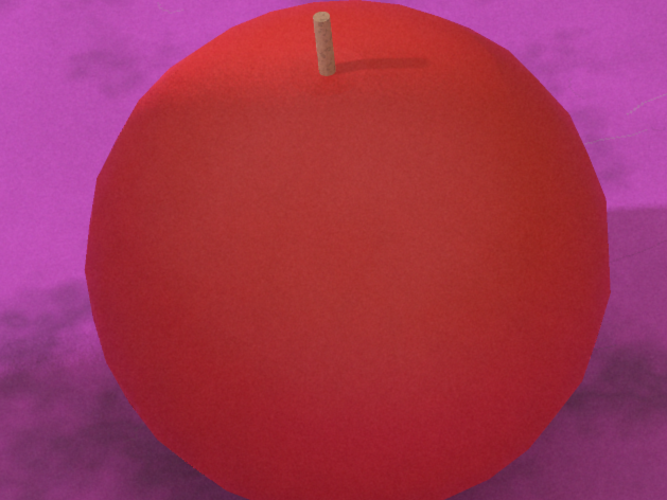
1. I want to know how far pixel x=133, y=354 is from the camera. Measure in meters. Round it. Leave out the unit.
0.57
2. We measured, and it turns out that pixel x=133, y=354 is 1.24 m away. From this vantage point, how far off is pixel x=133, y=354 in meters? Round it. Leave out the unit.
1.24
